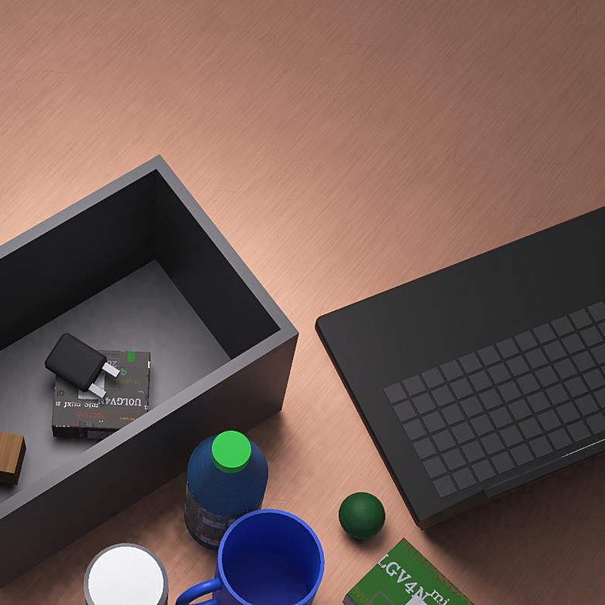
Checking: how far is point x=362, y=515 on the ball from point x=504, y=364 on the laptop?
20.8 cm
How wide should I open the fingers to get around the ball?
3.9 cm
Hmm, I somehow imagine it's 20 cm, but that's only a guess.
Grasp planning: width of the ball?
3.9 cm
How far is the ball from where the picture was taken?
122.2 cm
